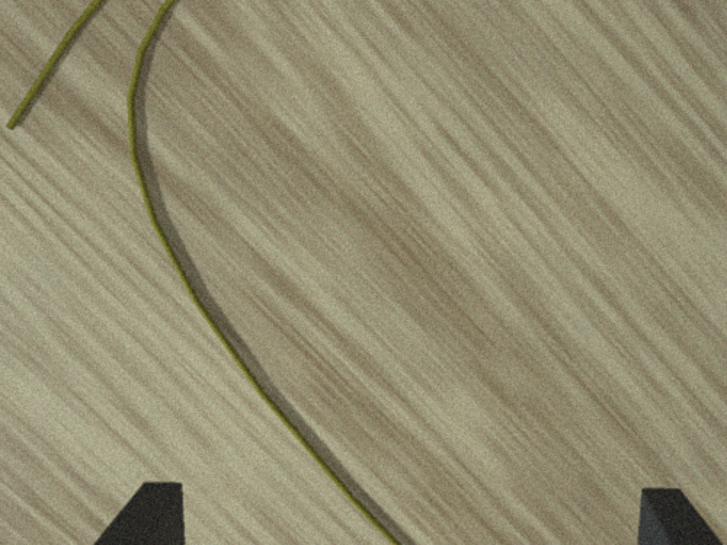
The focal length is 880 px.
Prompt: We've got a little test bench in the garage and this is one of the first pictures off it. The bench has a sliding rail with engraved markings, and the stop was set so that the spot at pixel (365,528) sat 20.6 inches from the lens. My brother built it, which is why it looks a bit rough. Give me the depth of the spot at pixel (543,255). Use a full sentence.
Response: The camera sees the spot at pixel (543,255) at a depth of 19.1 inches.

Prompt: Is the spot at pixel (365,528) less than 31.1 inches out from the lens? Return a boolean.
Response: true

